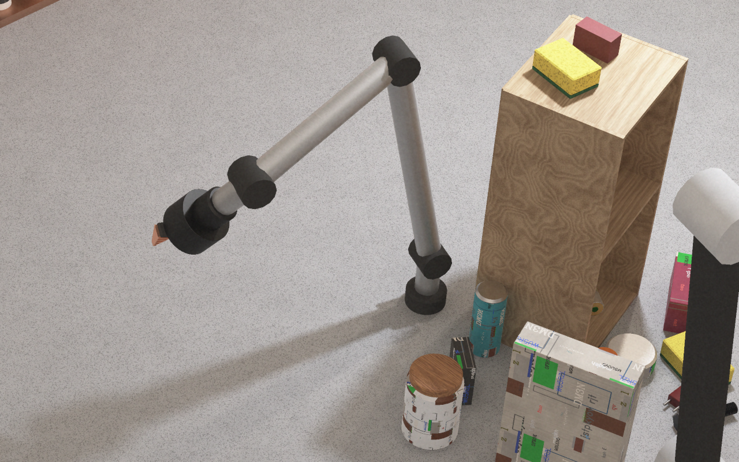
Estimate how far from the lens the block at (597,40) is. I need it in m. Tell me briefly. Around 2.88m.
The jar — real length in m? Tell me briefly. close to 0.15m
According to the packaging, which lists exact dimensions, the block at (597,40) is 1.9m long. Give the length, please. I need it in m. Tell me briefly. It looks closer to 0.07m, so I'd double-check that 1.9m.
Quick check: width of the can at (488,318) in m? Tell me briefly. About 0.05m across.
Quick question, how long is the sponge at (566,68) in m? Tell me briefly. 0.1m or so.
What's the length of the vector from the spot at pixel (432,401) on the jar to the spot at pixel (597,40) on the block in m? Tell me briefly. Roughly 0.6m in a straight line.
